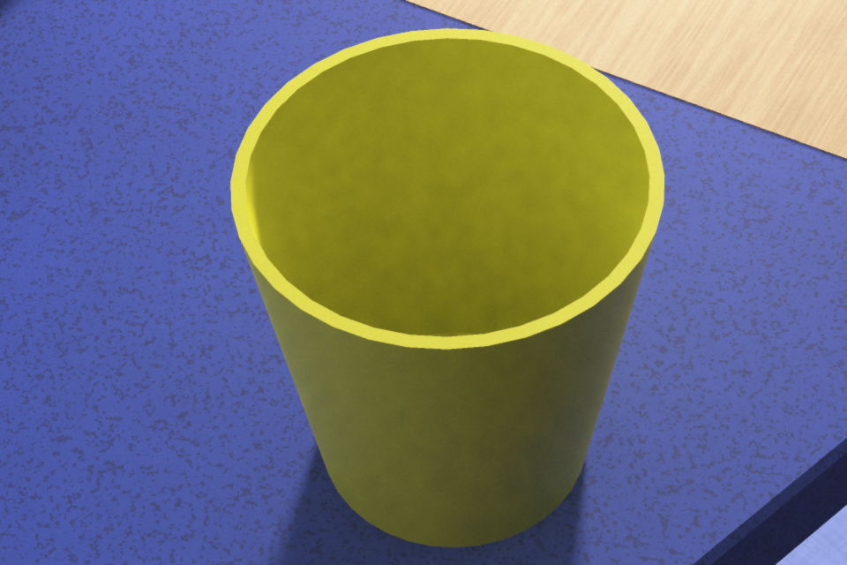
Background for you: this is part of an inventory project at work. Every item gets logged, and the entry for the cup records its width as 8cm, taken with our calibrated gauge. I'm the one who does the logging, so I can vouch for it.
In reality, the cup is 8cm wide.
